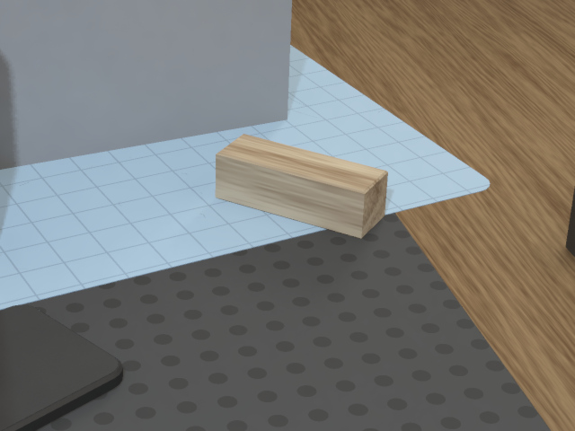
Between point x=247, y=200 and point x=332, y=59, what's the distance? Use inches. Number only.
95.2
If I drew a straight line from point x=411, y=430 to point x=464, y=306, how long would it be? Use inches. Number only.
65.2
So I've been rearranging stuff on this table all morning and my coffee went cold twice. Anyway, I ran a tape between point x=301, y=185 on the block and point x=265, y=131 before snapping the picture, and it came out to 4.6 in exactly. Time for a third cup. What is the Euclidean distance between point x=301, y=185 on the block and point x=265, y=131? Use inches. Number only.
4.6
